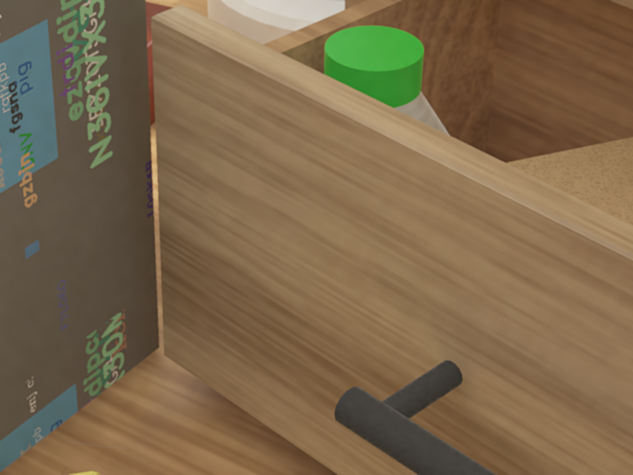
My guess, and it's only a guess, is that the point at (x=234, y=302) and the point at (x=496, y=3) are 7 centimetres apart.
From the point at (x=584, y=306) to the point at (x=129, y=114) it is 18 centimetres.
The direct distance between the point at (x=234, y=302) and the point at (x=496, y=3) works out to 16 centimetres.
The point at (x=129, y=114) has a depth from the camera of 51 centimetres.
